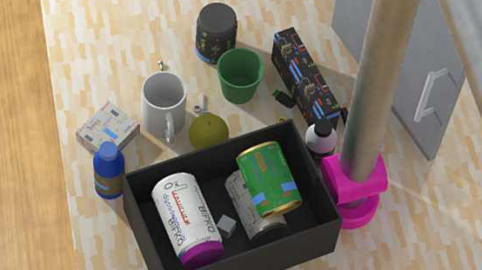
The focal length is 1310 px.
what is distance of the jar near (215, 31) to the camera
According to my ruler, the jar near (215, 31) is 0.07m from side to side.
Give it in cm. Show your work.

Physical size ≈ 7.0 cm (from the question)
Edges: (196, 31), (235, 35)
Apparent size = √((235 − 196)² + (35 − 31)²) = 39 px
Depth = focal length × physical size ÷ apparent size = 1310 × 7.0 ÷ 39 = 235.1 cm
